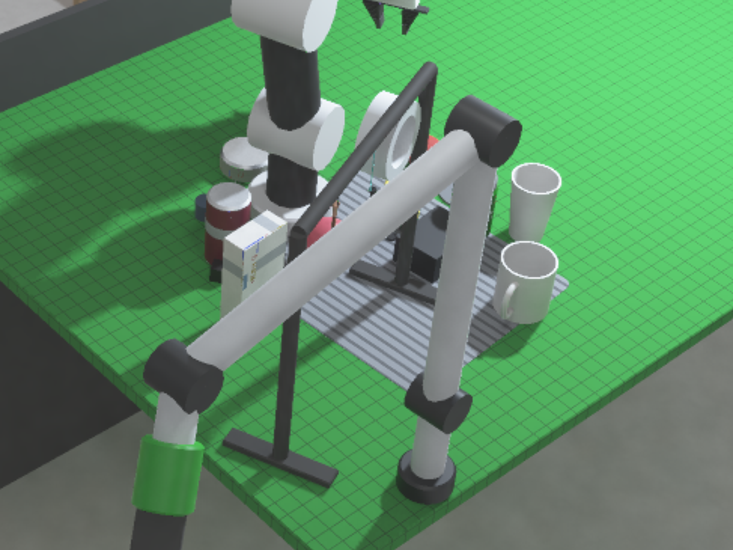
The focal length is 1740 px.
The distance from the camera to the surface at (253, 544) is 11.1 ft.
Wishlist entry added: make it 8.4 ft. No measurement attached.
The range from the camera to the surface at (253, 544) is 11.1 ft.
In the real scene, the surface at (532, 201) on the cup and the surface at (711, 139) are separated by 1.6 ft, point to point.
